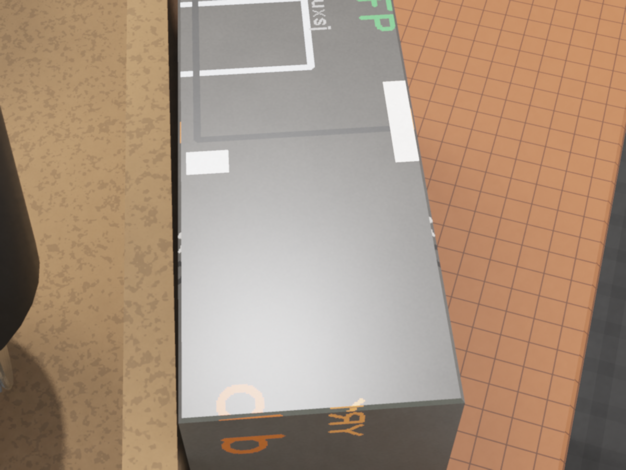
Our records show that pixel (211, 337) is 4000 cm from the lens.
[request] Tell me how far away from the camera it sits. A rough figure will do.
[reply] I think there's been a mix-up: it looks like 22 cm, not 4000 cm.
